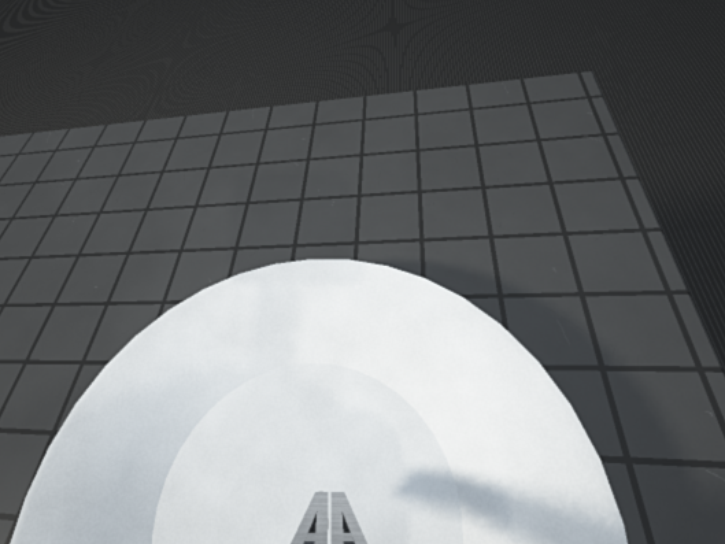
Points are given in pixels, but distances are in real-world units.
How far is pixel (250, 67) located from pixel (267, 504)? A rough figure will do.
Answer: 171 centimetres.
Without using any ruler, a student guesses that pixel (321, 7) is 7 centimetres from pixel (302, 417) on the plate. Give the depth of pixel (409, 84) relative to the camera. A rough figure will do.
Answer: 138 centimetres.
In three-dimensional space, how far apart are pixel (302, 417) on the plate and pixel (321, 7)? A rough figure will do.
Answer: 199 centimetres.
